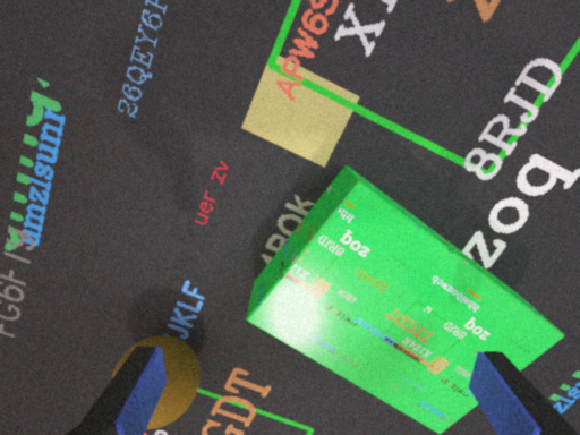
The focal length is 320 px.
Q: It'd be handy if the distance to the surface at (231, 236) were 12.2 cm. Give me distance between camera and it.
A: 15 cm
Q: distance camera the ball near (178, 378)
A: 14.3 cm
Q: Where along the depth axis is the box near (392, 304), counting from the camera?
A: 12.5 cm
